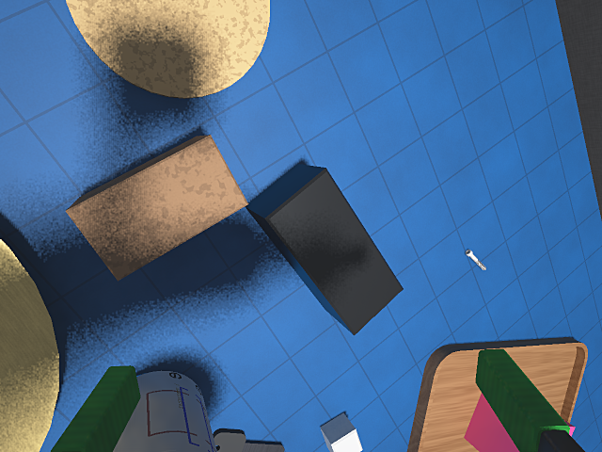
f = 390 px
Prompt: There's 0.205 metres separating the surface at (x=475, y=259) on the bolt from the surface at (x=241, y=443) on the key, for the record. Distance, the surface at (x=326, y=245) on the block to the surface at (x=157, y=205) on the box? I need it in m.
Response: Measured point to point, the surface at (x=326, y=245) on the block and the surface at (x=157, y=205) on the box are 0.083 metres apart.

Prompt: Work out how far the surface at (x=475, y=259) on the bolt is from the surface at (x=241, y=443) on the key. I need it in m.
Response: The Euclidean distance from the surface at (x=475, y=259) on the bolt to the surface at (x=241, y=443) on the key measures 0.205 metres.

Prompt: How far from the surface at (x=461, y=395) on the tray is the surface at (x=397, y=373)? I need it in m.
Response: The surface at (x=461, y=395) on the tray and the surface at (x=397, y=373) are 0.07 metres apart.

